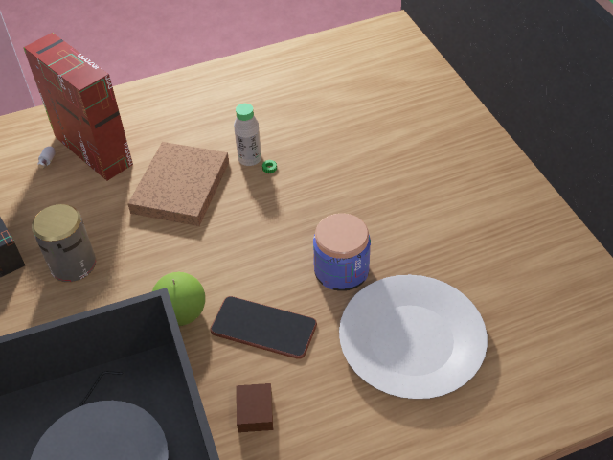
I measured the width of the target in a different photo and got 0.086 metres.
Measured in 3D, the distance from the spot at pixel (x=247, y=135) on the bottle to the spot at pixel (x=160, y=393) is 0.475 metres.
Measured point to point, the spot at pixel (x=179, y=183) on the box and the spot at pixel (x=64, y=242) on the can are 0.246 metres apart.
